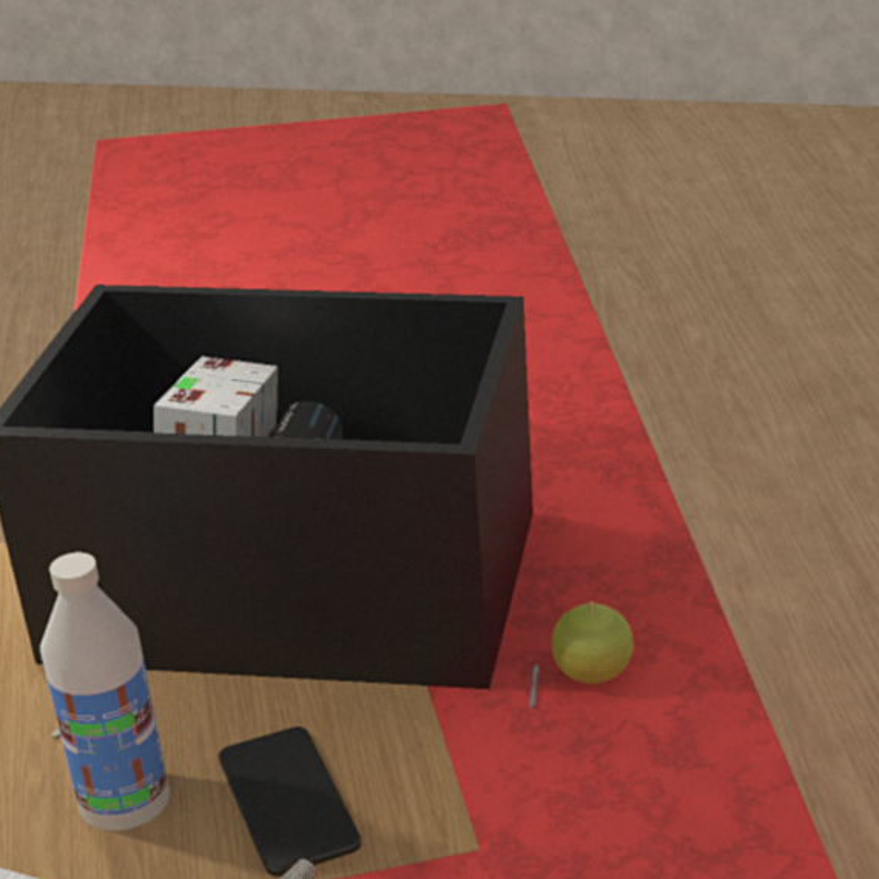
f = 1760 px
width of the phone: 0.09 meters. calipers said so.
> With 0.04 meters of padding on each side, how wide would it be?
0.17 meters
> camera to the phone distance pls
About 1.64 meters
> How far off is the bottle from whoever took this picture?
About 1.55 meters
